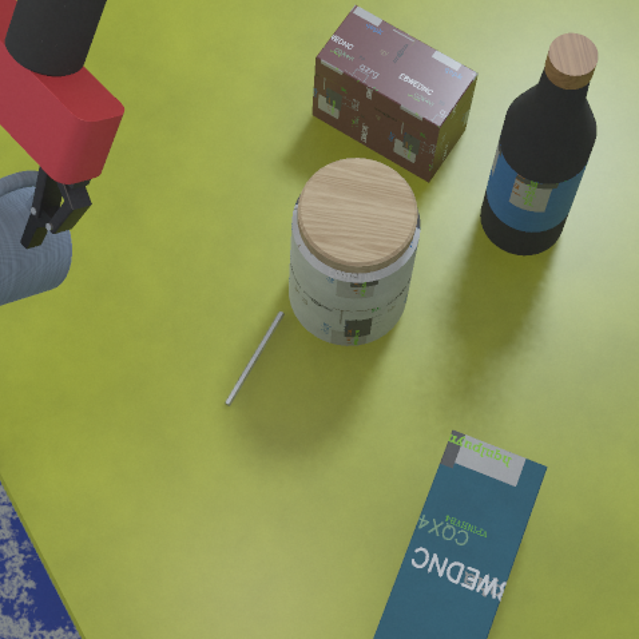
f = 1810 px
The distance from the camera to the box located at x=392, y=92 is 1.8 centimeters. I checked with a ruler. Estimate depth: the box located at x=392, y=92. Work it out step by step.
1.8 centimeters can't be right, so I'll go by the picture.
True size ~ 12.0 cm
Opposite edges: (320, 51), (463, 133)
Size in the image = sqrt((463 - 320)**2 + (133 - 51)**2) = 165 px
Distance = focal length * true size / size in the image = 1810 * 12.0 / 165 = 131.6 cm
